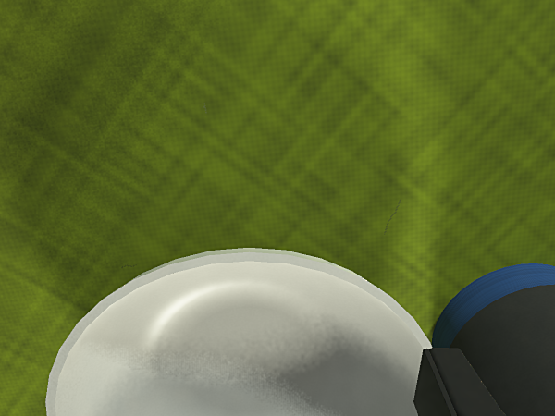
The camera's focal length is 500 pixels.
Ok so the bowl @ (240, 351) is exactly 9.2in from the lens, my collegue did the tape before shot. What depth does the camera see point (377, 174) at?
8.1in.
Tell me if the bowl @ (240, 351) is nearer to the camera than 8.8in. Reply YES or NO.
NO.
